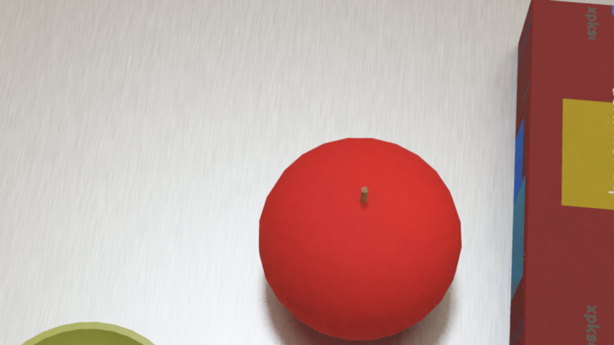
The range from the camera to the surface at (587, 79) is 21.8 inches.
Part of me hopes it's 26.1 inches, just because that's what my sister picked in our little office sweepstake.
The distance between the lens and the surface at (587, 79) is 21.8 inches.
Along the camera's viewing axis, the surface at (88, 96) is 23.5 inches out.
